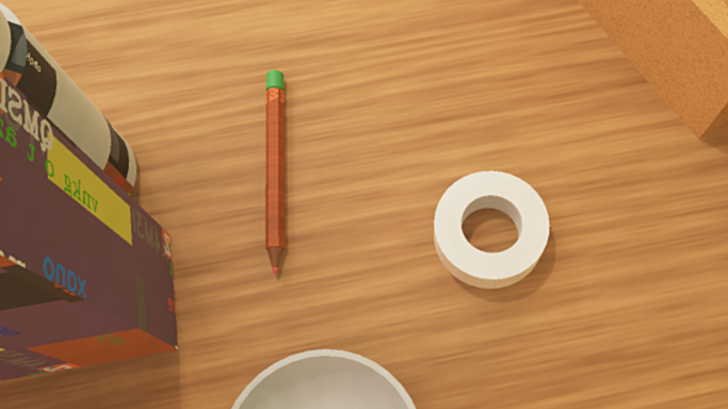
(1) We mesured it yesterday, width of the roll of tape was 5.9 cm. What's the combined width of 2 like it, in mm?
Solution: 118 mm.
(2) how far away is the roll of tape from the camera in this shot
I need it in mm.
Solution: 385 mm.
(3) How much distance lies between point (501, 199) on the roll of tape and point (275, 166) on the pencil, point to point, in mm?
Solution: 125 mm.
